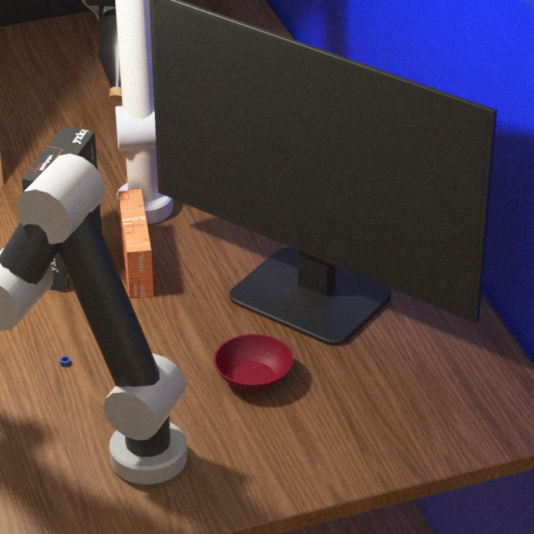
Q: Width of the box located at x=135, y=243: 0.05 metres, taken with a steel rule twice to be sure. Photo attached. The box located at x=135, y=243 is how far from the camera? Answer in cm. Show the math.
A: Physical size = 5.0 cm (from the question)
Endpoints: (122, 245), (149, 241)
Size in pixels = √((149 − 122)² + (245 − 241)²) = 27 px
Focal length ≈ 1830 px
Distance = focal length × physical size / size in pixels = 1830 × 5.0 / 27 = 338.9 cm
